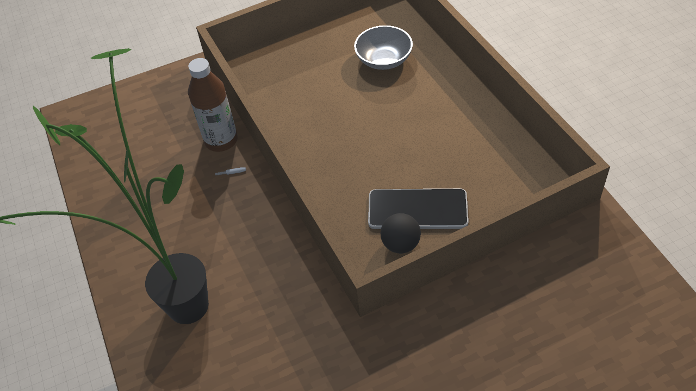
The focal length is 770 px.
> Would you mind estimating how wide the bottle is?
Around 54 millimetres
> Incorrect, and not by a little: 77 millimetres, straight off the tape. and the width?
77 millimetres
